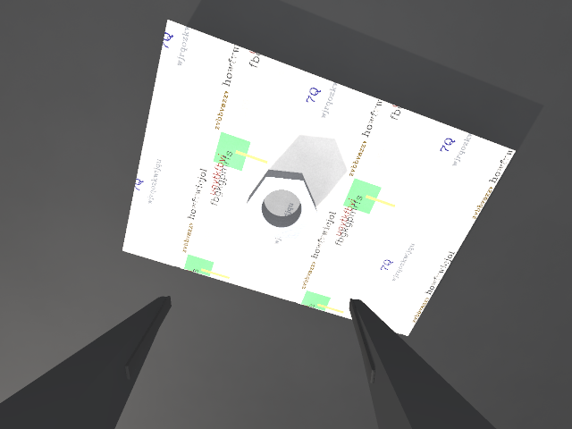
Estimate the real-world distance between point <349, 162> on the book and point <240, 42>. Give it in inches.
4.1
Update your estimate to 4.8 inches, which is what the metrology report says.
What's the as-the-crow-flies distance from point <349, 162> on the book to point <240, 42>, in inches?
4.8
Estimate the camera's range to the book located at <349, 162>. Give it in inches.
10
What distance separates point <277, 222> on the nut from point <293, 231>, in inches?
0.6
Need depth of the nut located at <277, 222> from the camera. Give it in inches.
10.1
